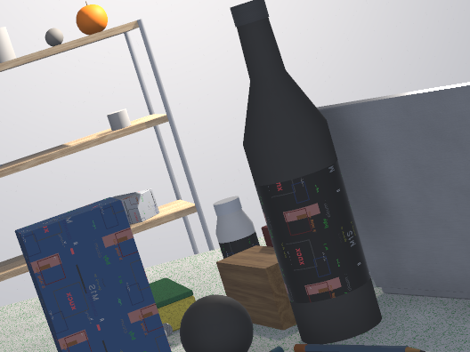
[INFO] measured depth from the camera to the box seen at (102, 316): 90 centimeters.
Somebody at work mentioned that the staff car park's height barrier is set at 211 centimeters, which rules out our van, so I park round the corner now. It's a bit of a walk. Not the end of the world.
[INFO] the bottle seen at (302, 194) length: 30 centimeters.
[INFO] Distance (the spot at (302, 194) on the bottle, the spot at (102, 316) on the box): 20 centimeters.
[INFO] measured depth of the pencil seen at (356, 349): 91 centimeters.
